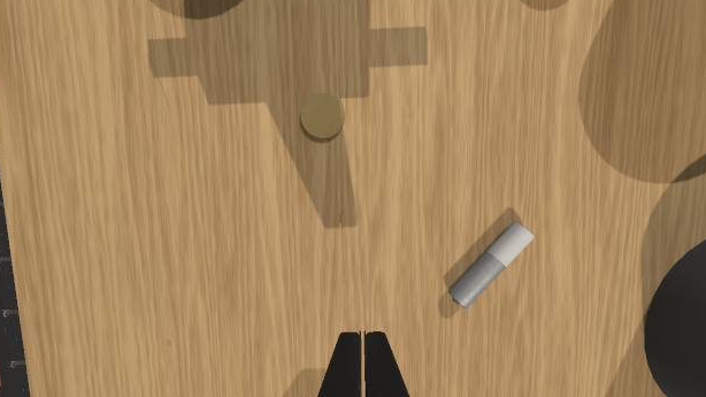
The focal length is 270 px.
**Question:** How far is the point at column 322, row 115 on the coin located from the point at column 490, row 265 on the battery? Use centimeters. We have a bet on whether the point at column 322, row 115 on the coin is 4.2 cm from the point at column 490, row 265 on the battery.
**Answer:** About 9.9 cm apart.

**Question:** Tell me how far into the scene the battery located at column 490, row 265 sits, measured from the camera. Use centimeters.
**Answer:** It's roughly 11.9 cm from the lens.

